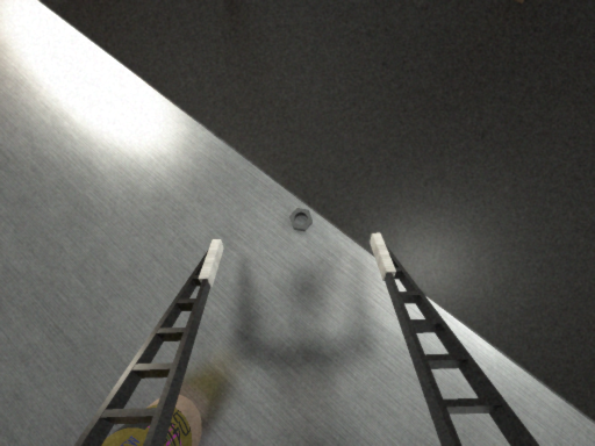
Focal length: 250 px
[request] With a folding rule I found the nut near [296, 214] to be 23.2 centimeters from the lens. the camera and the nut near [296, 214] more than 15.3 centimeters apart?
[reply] Yes.
